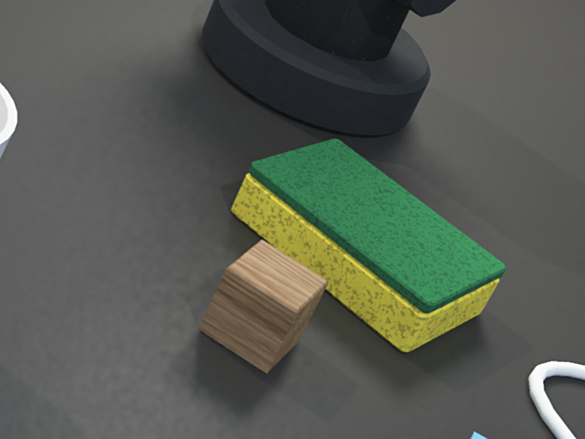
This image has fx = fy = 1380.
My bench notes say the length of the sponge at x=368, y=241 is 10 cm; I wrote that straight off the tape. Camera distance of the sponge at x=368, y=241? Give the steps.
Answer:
Real size = 10.0 cm (from the question)
Opposite edges: (257, 160), (468, 319)
Size in pixels = √((468 - 257)² + (319 - 160)²) = 264 px
Depth = focal length · real size / size in pixels = 1380 · 10.0 / 264 = 52.3 cm
